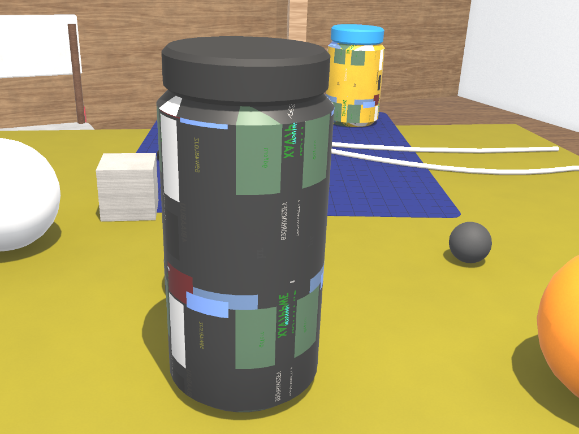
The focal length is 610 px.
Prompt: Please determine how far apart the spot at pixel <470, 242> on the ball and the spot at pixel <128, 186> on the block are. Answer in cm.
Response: About 22 cm

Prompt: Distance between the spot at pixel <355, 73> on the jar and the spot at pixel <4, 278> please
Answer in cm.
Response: About 42 cm

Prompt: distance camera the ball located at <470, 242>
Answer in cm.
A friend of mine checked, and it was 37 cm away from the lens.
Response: 37 cm

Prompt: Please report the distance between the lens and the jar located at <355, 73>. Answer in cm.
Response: About 65 cm

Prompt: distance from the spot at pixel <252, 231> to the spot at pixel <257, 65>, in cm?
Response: About 6 cm

